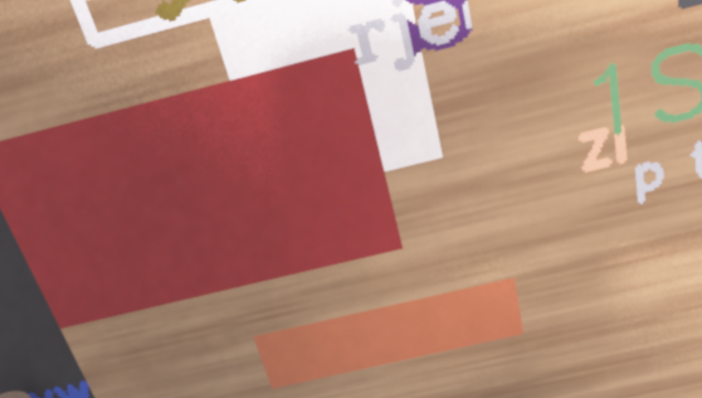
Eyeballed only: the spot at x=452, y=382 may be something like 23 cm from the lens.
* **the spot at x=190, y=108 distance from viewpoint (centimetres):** 9
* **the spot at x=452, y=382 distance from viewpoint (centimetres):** 11
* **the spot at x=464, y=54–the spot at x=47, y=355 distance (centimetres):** 9
